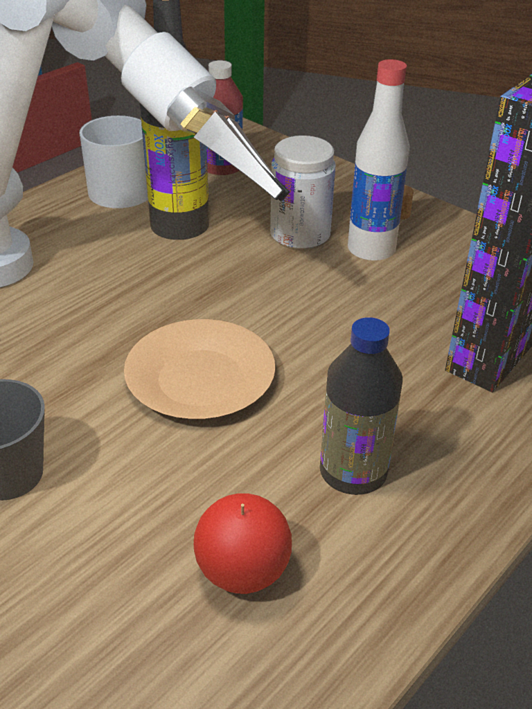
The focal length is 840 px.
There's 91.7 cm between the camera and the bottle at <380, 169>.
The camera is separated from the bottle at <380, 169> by 91.7 cm.
